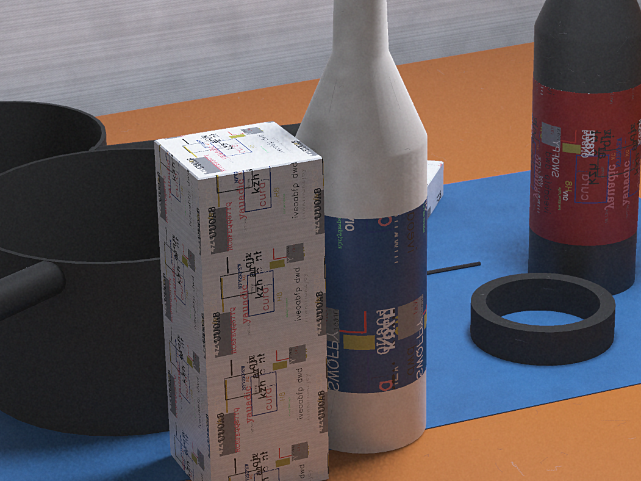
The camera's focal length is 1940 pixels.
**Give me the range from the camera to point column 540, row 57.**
It's about 130.8 centimeters away.

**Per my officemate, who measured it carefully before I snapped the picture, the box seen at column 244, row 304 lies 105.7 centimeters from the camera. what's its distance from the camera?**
105.7 centimeters, as you mentioned.

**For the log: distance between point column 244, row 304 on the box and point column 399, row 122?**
It comes to 13.5 centimeters.

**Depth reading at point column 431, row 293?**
That's 136.3 centimeters.

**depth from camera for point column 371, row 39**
It's 107.7 centimeters away.

